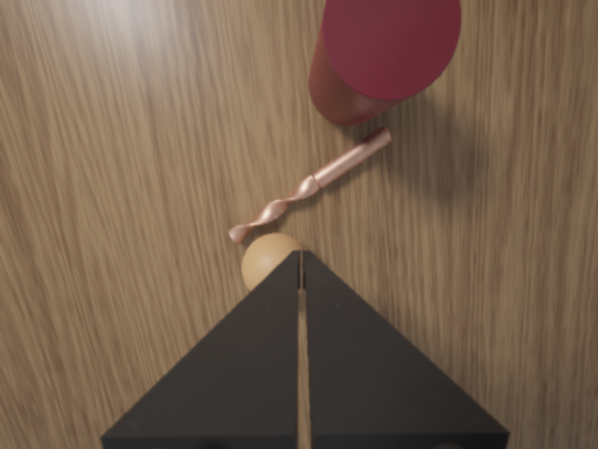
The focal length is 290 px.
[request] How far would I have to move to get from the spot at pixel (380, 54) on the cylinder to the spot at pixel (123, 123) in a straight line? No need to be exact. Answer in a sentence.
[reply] They're about 16 centimetres apart.
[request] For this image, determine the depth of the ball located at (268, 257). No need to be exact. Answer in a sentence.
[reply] I'd estimate 16 centimetres.
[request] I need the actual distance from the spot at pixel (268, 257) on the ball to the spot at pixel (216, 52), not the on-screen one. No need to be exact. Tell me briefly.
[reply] Looks like 13 centimetres.
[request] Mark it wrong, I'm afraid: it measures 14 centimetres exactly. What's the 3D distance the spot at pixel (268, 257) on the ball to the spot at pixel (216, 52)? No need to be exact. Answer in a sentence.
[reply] I get 14 centimetres.
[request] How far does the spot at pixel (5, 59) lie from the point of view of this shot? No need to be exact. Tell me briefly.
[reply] 19 centimetres.
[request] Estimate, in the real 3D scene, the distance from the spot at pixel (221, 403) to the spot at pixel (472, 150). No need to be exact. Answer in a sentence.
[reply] It comes to 23 centimetres.
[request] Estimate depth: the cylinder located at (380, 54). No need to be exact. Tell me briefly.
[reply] 12 centimetres.
